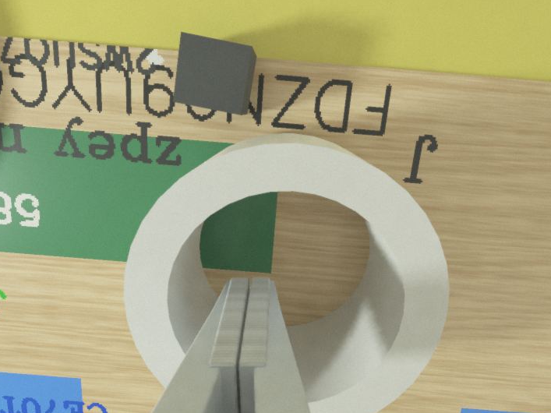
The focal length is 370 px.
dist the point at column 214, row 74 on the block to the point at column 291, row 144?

My estimate is 41 millimeters.

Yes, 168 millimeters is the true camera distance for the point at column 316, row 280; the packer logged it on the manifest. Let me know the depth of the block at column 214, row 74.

124 millimeters from the camera.

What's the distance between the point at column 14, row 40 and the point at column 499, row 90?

It comes to 192 millimeters.

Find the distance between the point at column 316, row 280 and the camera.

From what you told me, 168 millimeters.

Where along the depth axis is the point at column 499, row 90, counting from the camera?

It's 146 millimeters away.

